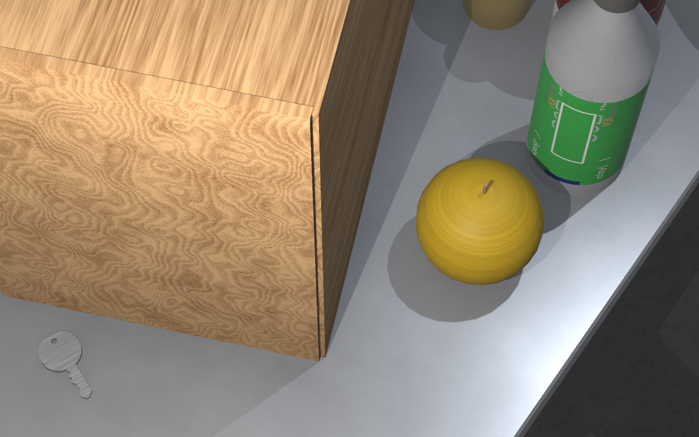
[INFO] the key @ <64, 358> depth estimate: 101.2 centimeters
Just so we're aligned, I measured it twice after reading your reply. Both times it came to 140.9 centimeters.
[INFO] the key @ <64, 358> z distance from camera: 140.9 centimeters
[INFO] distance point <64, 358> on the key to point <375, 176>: 34.4 centimeters
